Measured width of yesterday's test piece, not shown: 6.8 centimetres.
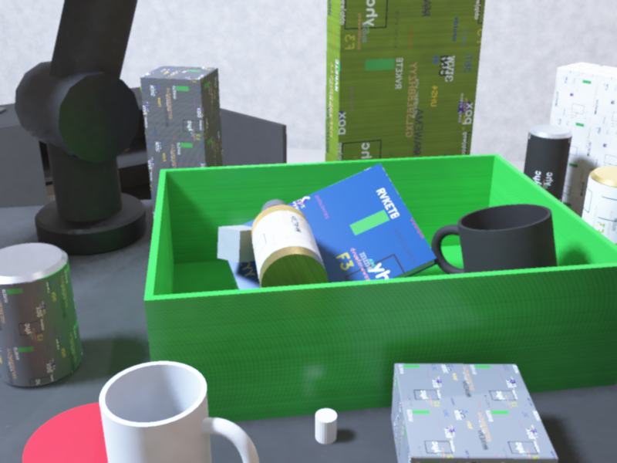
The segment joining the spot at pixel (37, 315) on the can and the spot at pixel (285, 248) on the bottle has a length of 21.8 centimetres.
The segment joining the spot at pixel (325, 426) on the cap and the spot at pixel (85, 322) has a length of 30.3 centimetres.
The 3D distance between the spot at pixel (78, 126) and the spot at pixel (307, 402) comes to 43 centimetres.
